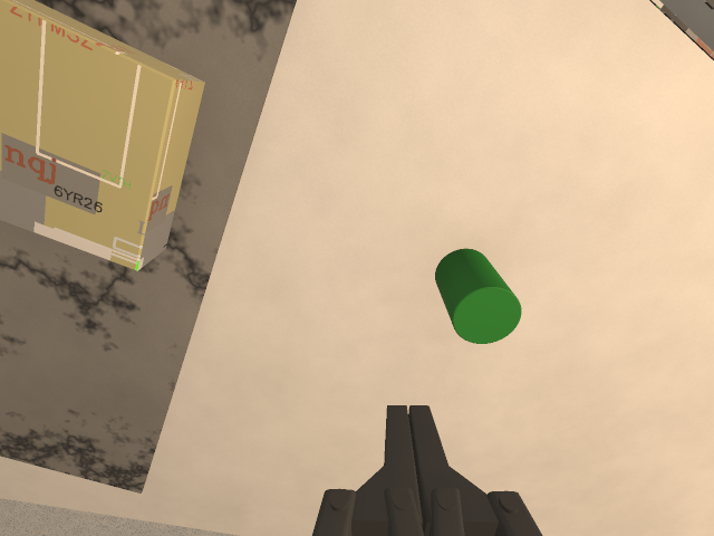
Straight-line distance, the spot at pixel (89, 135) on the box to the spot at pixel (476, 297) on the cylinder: 16.3 centimetres.
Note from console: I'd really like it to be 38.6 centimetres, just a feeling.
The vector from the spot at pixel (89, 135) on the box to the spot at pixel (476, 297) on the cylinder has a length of 16.3 centimetres.
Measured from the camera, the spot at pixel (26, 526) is 191.8 centimetres away.
